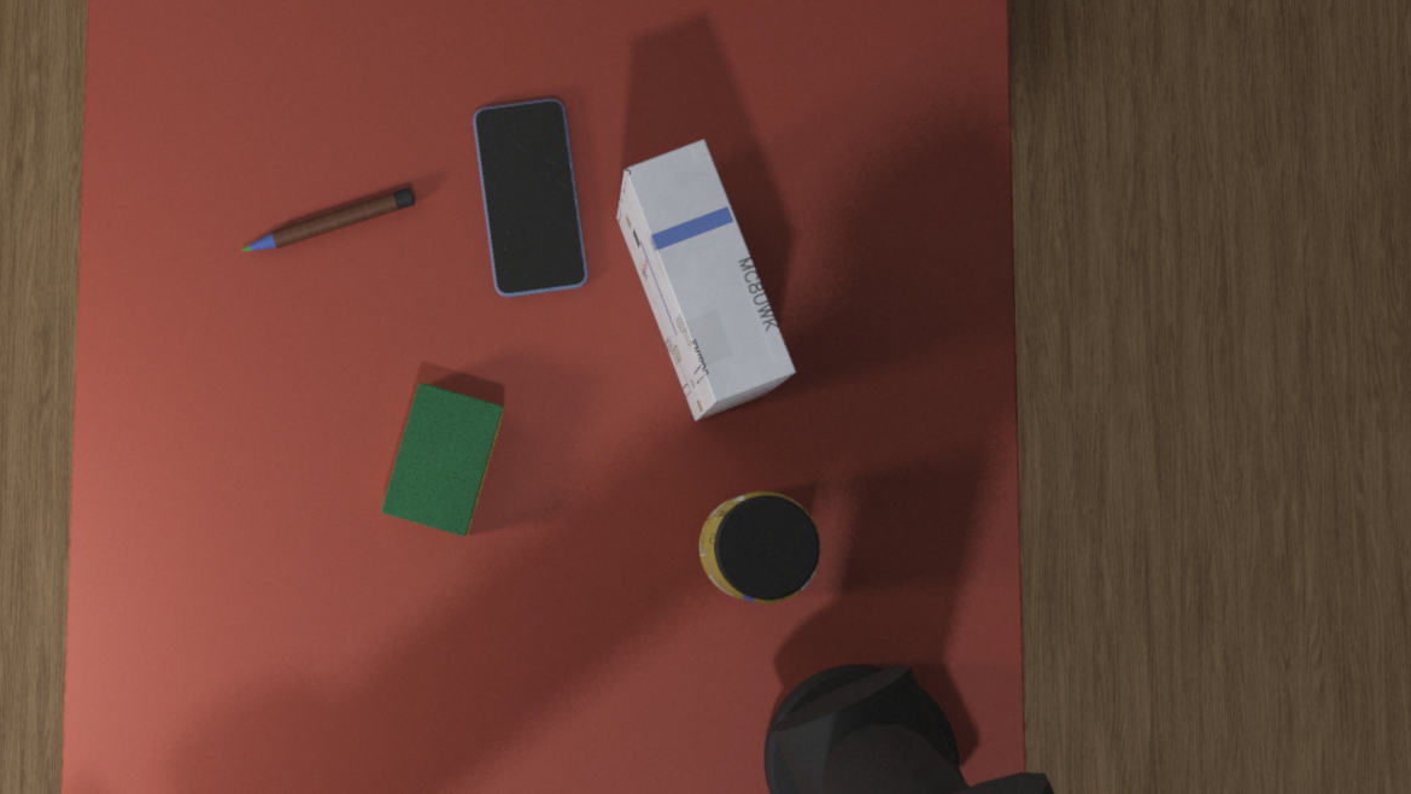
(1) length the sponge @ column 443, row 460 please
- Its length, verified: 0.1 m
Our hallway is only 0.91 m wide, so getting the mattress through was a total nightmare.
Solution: 0.1 m
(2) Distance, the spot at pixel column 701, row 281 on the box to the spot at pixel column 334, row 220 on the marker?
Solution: roughly 0.33 m
